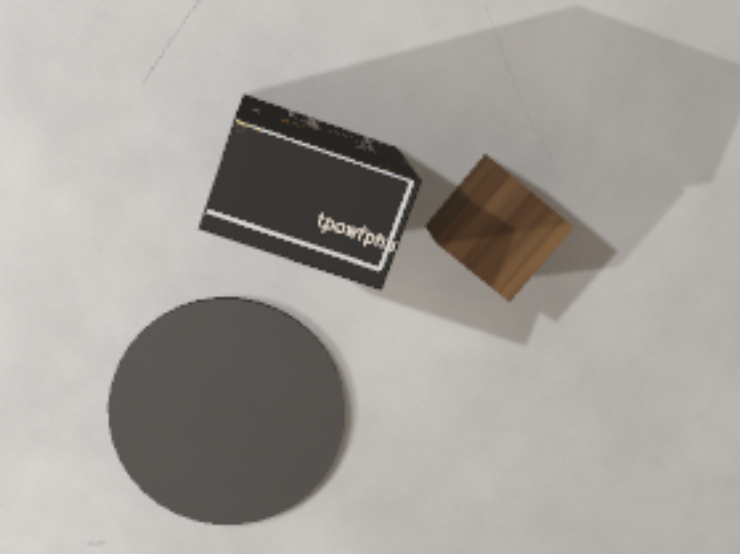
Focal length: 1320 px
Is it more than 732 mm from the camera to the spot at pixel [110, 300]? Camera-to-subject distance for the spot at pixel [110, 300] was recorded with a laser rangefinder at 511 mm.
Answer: No
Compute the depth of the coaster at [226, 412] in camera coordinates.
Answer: That's 519 mm.
